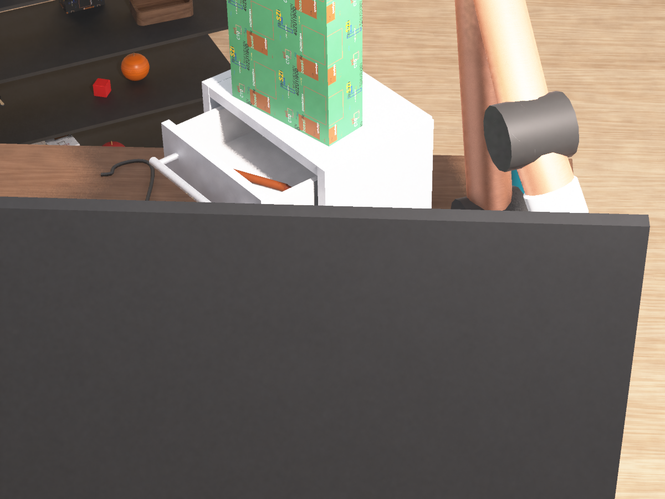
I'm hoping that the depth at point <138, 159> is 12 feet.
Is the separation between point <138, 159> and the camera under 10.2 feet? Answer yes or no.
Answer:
yes
